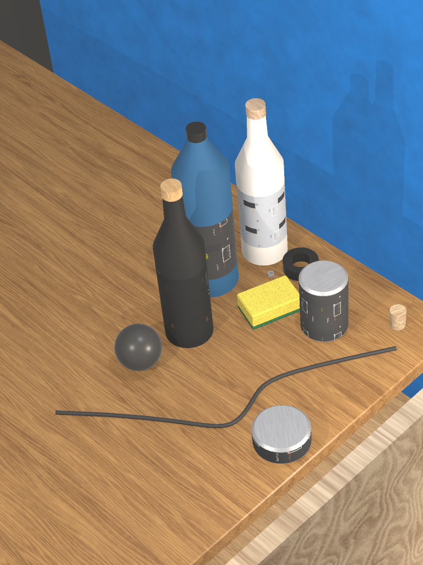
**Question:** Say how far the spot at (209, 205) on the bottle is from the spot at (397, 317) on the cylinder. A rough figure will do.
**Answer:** Looks like 0.3 metres.

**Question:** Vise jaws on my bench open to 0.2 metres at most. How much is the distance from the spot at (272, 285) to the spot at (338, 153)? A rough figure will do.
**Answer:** 0.6 metres or so.

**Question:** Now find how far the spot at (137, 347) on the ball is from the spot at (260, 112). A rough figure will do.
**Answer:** Around 0.4 metres.

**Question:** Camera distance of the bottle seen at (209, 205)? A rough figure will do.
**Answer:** About 2 metres.

